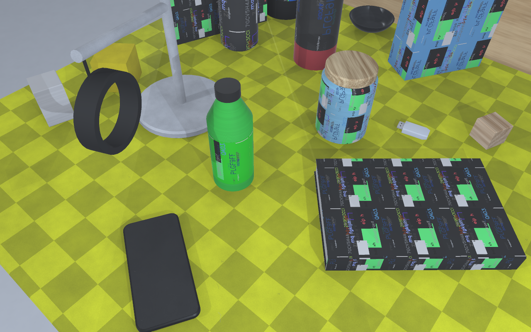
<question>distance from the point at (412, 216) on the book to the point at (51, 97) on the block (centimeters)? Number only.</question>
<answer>53.3</answer>
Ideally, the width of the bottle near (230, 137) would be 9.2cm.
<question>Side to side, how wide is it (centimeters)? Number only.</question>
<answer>5.4</answer>
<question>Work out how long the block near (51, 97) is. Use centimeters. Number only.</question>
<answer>7.6</answer>
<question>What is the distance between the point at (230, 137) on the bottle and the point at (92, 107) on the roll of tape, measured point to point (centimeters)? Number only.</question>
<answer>15.6</answer>
